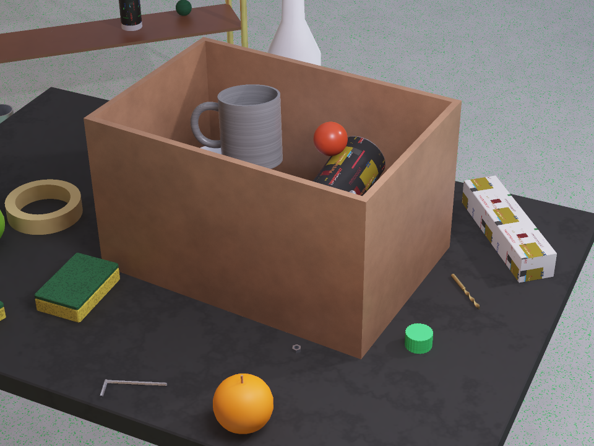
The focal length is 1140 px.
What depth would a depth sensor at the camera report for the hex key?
1.3 m
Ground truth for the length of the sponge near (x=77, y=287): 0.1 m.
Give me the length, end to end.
0.1 m
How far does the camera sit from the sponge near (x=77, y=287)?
1.39 m
